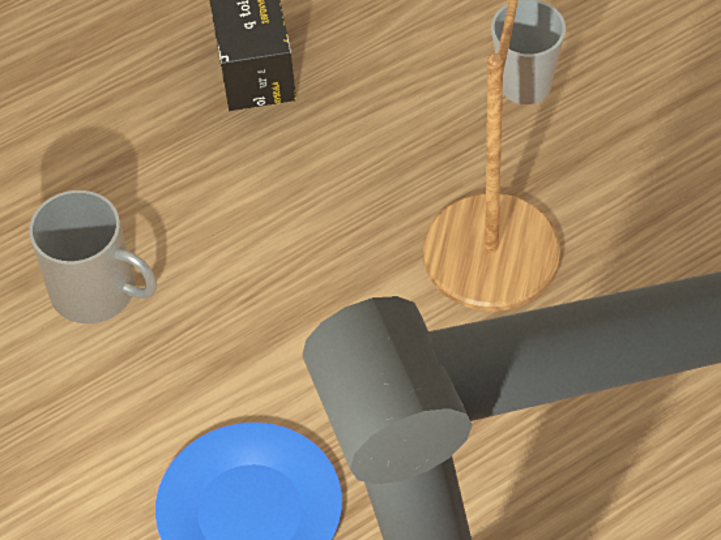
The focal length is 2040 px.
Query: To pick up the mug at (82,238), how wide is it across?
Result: 0.3 feet
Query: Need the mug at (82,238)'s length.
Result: 0.4 feet
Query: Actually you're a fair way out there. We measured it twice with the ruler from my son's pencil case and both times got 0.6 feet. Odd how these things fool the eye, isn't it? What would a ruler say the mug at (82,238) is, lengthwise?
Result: 0.6 feet
